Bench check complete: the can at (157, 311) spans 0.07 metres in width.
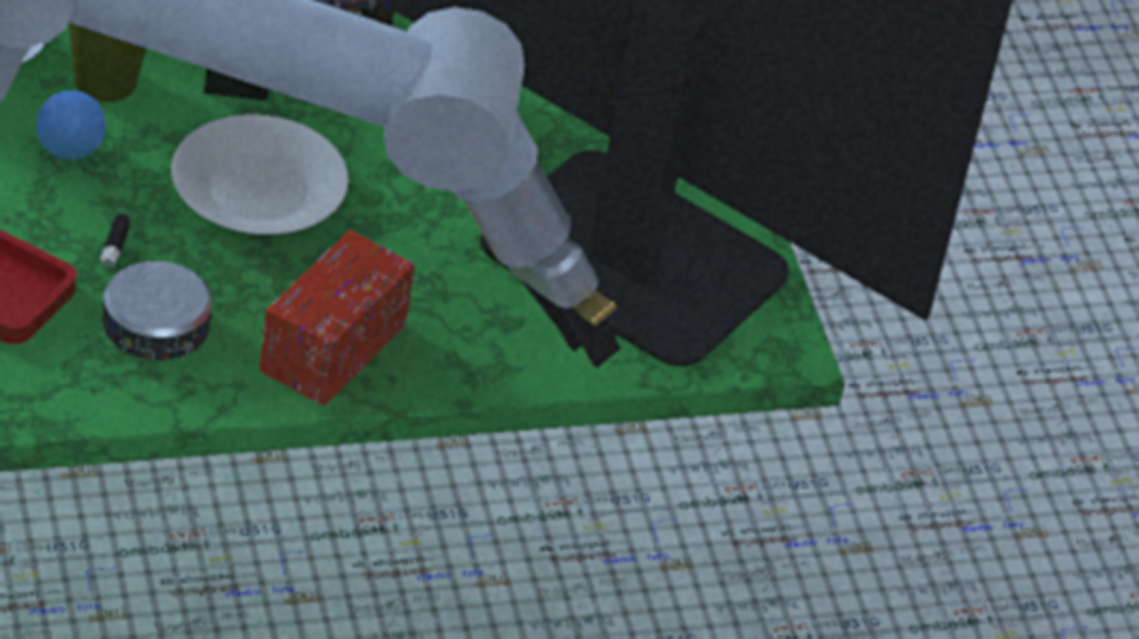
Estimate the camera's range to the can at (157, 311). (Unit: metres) 2.72
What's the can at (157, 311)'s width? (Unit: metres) 0.07
